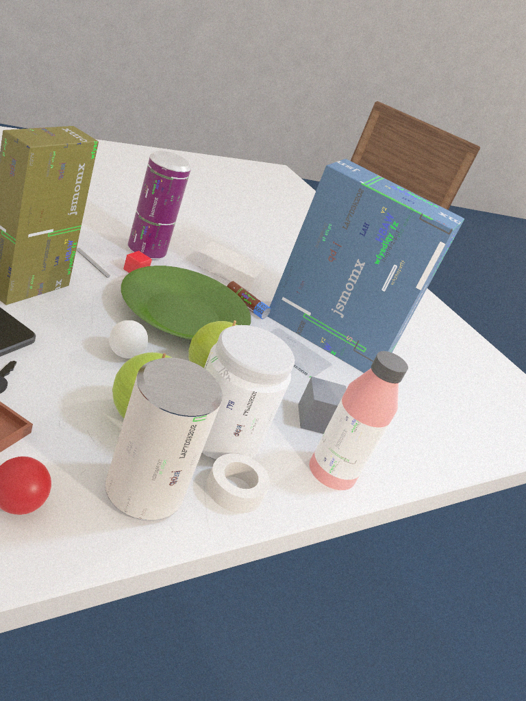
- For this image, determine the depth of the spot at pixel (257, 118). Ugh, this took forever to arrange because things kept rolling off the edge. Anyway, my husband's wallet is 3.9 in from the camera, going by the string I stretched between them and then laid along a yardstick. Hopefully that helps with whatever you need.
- 152.9 in.
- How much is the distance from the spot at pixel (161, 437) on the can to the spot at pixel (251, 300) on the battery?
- 15.8 in.
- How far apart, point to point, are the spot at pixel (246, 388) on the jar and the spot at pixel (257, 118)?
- 141 in.
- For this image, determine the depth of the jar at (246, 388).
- 22.6 in.
